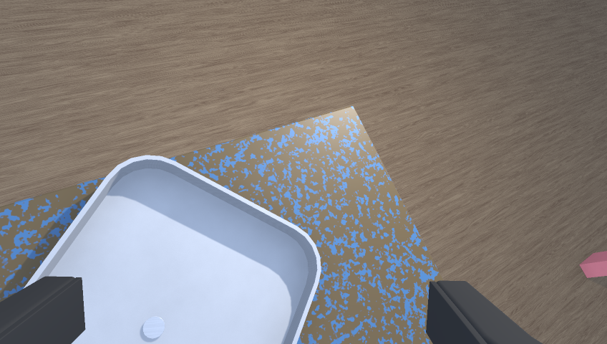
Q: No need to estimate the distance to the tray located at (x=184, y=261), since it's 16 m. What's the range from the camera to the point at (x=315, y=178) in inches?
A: Approx. 20.1 inches
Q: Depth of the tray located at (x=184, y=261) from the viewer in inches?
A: It looks closer to 16.3 inches, so I'd double-check that 16 m.
